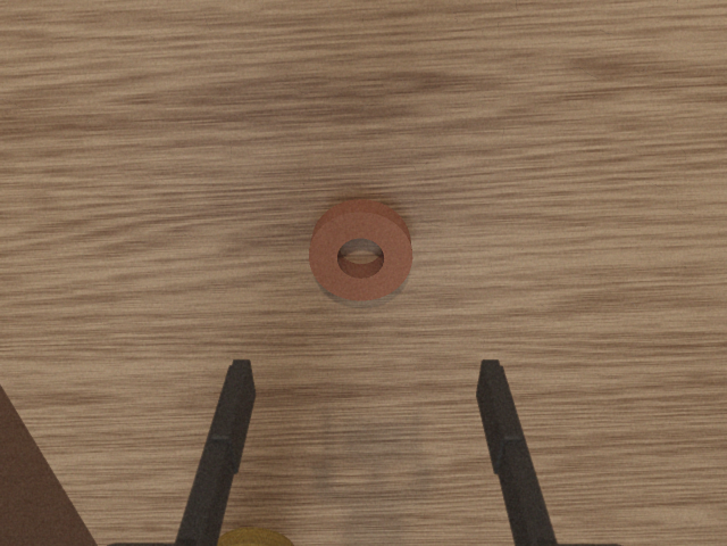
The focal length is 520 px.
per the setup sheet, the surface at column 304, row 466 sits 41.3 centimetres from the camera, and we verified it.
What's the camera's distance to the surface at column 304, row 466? 41.3 centimetres
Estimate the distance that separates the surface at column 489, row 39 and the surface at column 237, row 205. 15.3 centimetres
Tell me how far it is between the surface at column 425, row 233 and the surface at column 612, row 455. 24.9 centimetres
